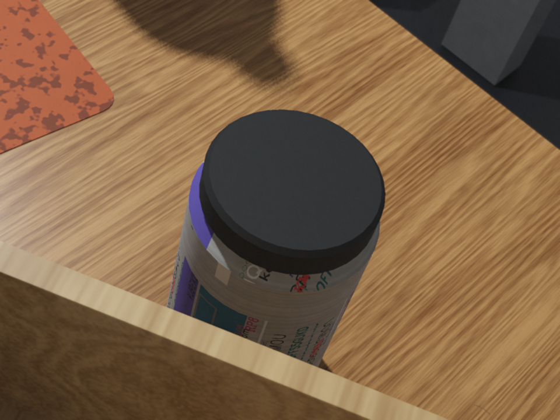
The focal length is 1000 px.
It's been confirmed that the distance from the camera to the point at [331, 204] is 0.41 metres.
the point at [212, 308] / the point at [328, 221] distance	0.07 metres
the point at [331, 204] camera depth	0.41 metres
